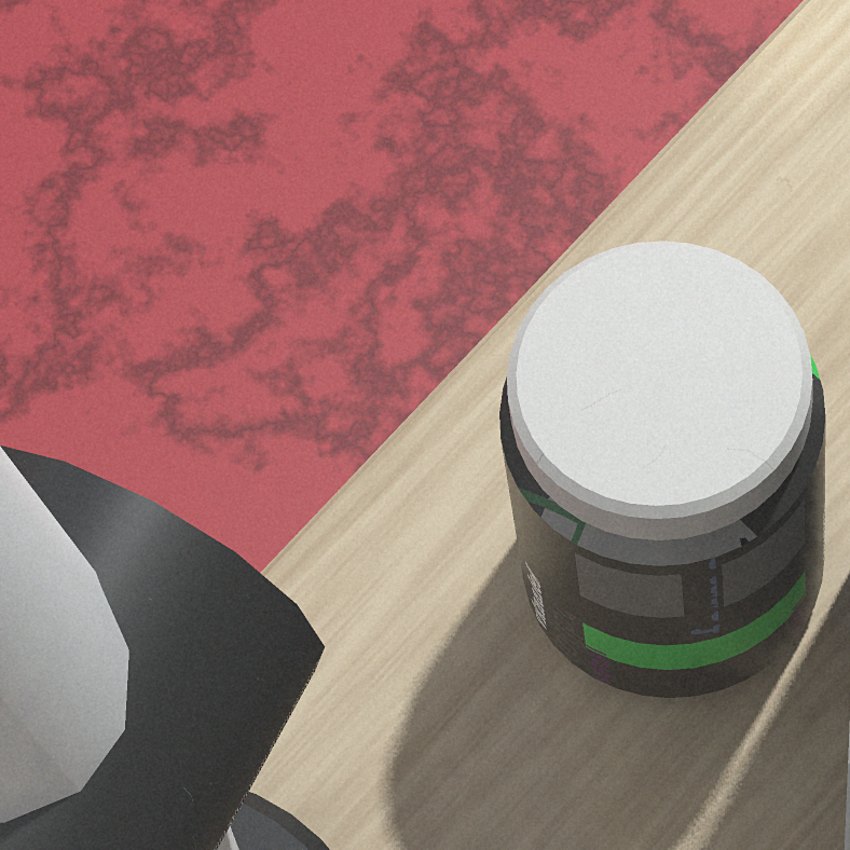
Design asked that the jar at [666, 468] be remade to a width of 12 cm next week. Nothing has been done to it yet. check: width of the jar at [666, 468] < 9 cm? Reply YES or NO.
YES
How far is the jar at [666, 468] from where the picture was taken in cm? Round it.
87 cm
